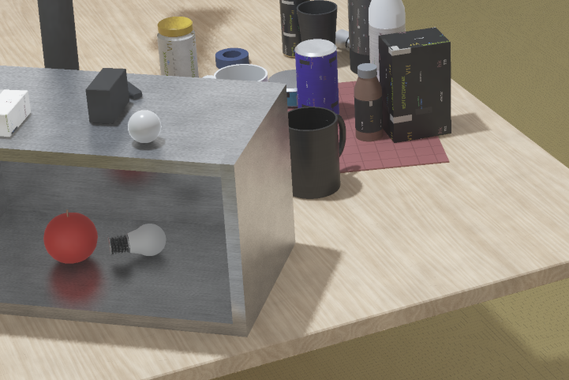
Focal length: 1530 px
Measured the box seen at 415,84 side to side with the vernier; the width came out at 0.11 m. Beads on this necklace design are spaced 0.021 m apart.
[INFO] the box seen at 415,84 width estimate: 0.11 m.
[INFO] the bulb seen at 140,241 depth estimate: 2.1 m.
